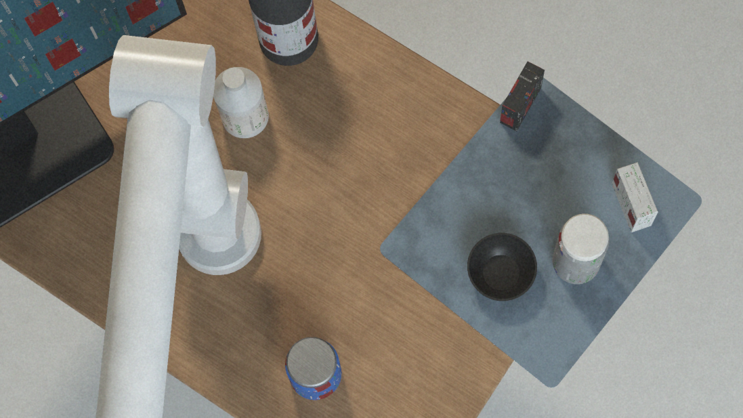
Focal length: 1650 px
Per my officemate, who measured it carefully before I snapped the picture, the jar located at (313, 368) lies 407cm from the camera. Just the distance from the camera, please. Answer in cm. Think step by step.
Depth = 407.0 cm (as stated)
There's nothing to calculate: the depth is 407.0 cm.
